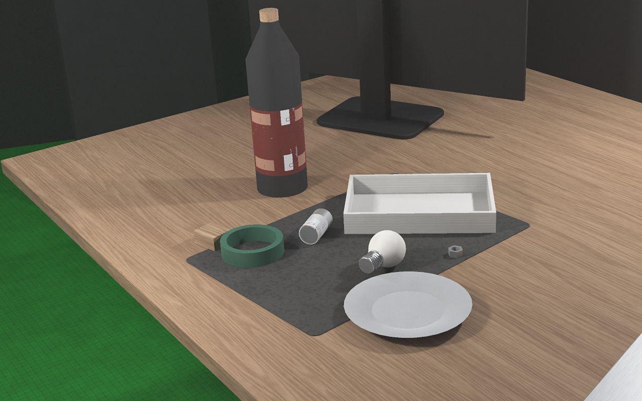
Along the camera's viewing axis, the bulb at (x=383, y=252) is 4.6 ft out.
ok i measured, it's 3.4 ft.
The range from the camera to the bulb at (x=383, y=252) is 3.4 ft.
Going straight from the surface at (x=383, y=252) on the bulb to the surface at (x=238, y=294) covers 0.5 ft.
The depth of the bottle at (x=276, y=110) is 3.9 ft.
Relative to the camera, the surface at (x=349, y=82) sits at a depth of 5.4 ft.
